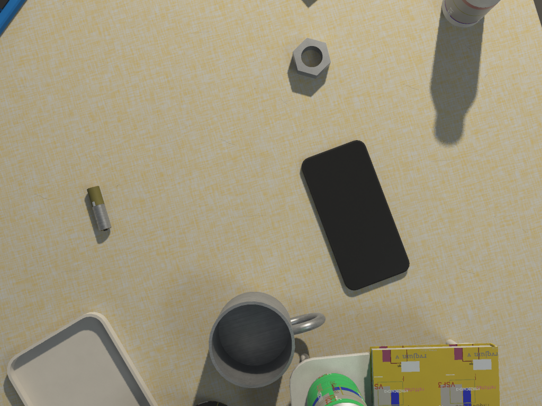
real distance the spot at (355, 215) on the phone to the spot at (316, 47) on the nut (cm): 19.5
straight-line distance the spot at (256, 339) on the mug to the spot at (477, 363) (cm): 25.2
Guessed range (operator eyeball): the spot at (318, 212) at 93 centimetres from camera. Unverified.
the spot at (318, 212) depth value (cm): 86.6
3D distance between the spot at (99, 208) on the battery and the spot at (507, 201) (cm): 46.6
